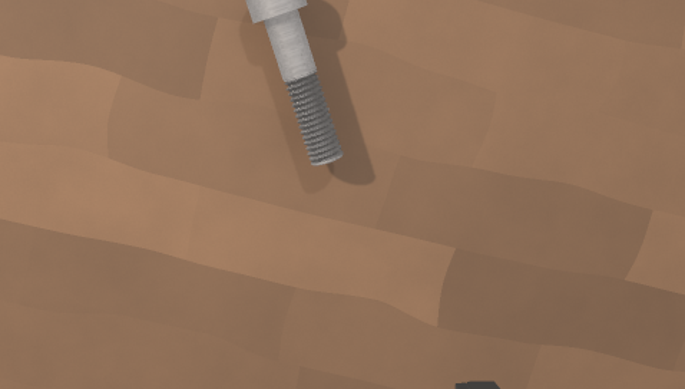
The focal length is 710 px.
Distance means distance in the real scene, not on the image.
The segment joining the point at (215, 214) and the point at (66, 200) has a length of 70 mm.
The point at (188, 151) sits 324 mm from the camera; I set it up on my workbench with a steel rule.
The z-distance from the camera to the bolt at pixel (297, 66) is 303 mm.
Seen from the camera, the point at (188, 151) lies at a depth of 324 mm.
